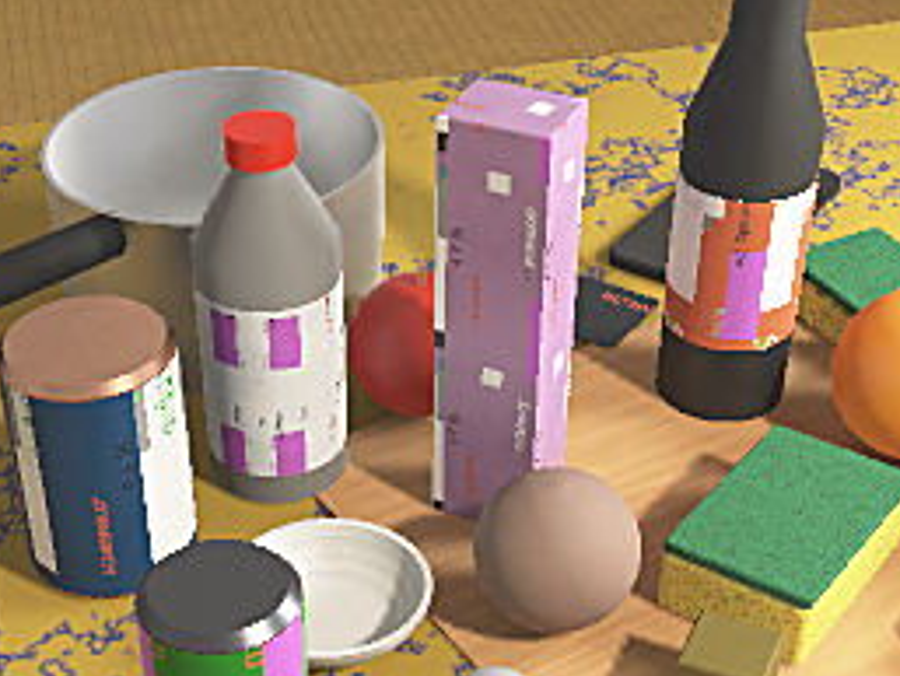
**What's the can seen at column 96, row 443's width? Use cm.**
7.2 cm.

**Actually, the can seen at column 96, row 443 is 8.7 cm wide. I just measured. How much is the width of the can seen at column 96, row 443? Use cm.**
8.7 cm.

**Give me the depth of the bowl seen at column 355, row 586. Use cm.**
87.5 cm.

